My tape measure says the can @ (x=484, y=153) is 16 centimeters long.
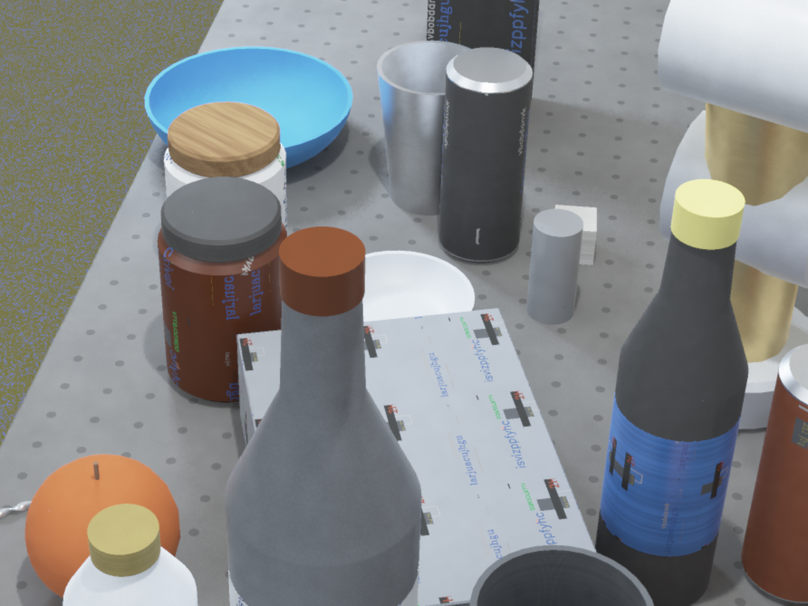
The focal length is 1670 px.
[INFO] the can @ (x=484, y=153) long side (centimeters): 16
